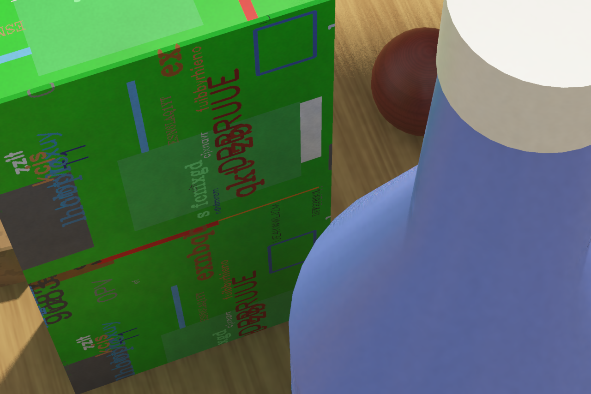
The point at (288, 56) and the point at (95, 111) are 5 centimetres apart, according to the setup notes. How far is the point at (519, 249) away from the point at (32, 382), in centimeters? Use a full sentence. The point at (519, 249) and the point at (32, 382) are 29.7 cm apart.
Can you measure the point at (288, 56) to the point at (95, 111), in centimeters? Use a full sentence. As the crow flies, the point at (288, 56) to the point at (95, 111) is 5 cm.
